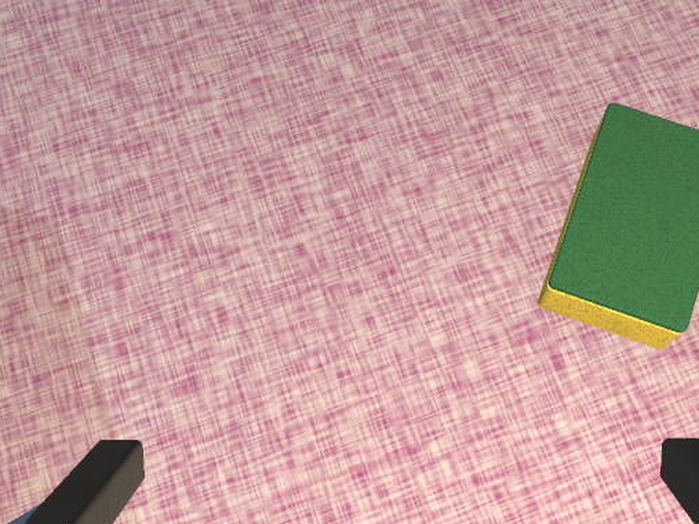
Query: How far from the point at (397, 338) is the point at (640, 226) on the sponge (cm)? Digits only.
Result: 13.5
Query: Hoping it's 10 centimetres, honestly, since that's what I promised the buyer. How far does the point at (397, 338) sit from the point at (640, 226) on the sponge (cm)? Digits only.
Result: 13.5
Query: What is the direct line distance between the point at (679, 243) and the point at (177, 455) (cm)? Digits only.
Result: 27
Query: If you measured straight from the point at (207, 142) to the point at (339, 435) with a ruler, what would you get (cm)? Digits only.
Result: 18
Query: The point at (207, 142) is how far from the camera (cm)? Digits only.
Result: 50.1
